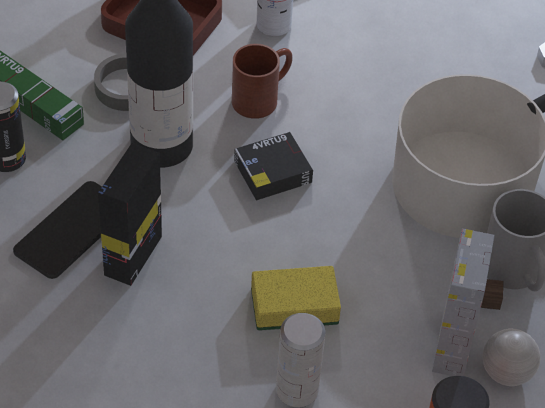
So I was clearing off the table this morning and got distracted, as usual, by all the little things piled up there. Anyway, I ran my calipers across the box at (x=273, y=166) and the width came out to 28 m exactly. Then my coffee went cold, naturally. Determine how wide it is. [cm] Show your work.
28 m can't be right, so I'll go by the picture.
Depth ≈ 210.8 cm
Opposite edges: (242, 175), (304, 155)
Size in the image = √((304 − 242)² + (175 − 155)²) = 65 px
Focal length ≈ 1530 px
Real size = depth × size in the image / focal length = 210.8 × 65 / 1530 = 9.0 cm
